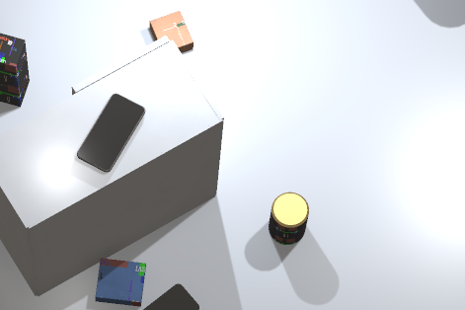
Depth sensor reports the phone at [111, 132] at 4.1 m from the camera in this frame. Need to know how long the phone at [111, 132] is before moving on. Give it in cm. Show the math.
Distance from the camera = 410.0 cm (as stated)
Endpoints: (91, 165), (130, 99)
Apparent size = sqrt((130 - 91)**2 + (165 - 99)**2) = 77 px
Focal length ~ 2230 px
Physical size = distance from the camera * apparent size / focal length = 410.0 * 77 / 2230 = 14.2 cm
